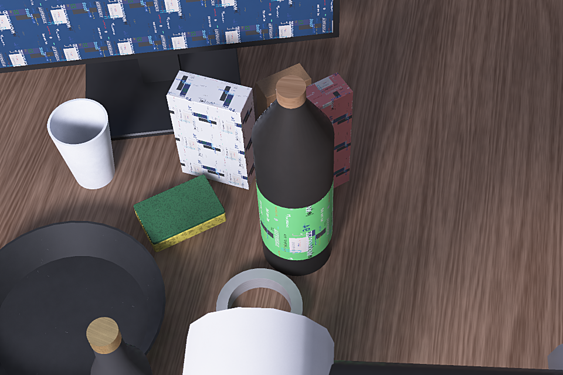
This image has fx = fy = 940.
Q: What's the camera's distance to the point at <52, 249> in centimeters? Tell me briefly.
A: Roughly 118 centimeters from the viewpoint.
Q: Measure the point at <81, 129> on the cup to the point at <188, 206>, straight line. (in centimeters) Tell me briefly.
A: I'd say 18 centimeters.
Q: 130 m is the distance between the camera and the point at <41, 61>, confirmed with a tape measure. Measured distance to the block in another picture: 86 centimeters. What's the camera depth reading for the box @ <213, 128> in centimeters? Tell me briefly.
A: The depth is 115 centimeters.
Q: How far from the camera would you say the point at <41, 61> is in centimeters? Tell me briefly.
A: About 127 centimeters, going by the photo. Is 130 m a typo?
